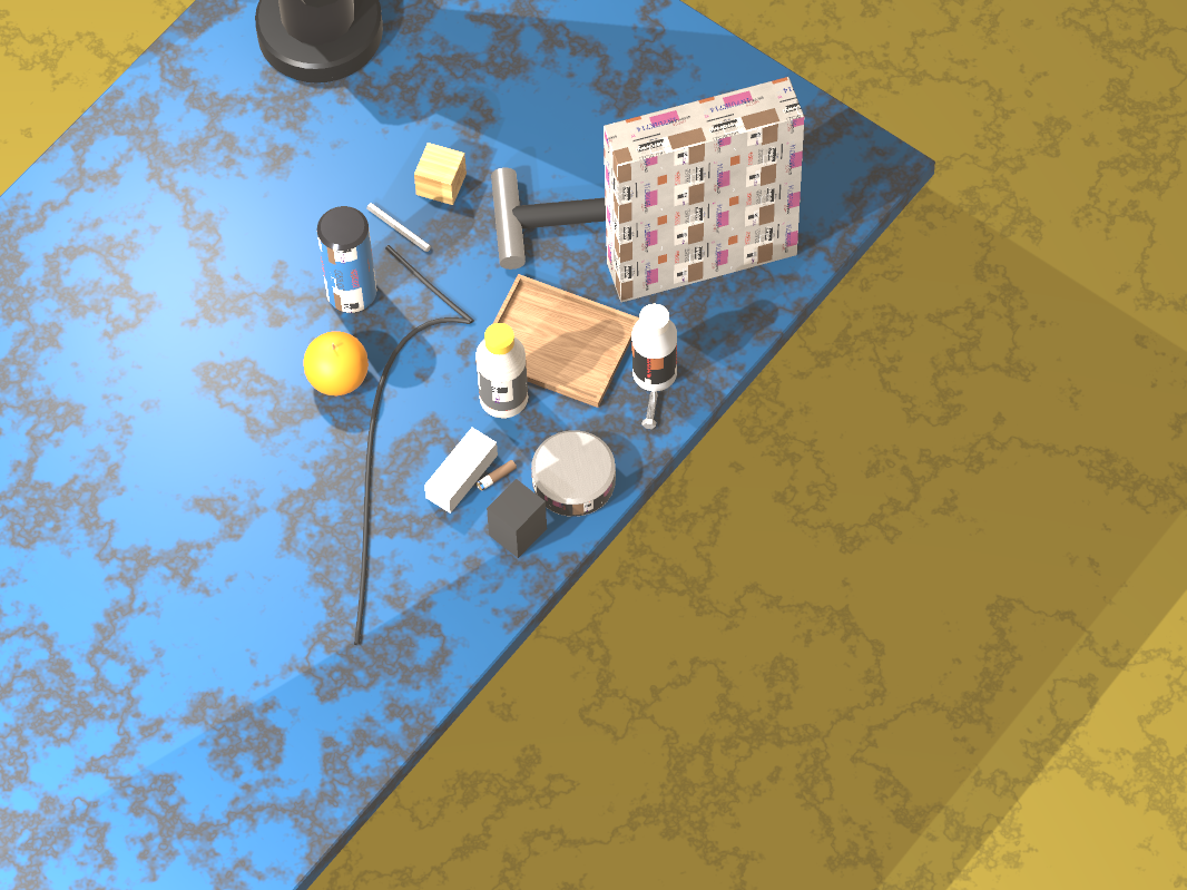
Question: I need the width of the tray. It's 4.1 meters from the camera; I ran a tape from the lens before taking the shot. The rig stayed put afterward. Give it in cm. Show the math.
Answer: Depth: about 410.0 cm (given)
Edges: (496, 318), (620, 363)
Size in the image = sqrt((620 - 496)^2 + (363 - 318)^2) = 132 px
Focal length: about 3950 px
Actual size = depth * size in the image / focal length = 410.0 * 132 / 3950 = 13.7 cm
